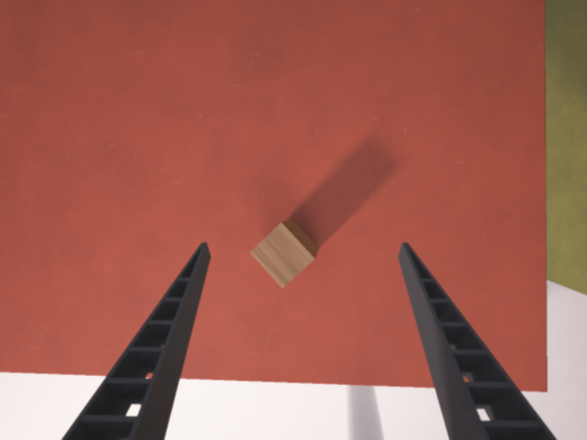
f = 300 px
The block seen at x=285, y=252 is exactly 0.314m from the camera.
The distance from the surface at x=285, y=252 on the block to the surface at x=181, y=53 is 0.295m.
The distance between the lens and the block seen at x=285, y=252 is 0.314m.
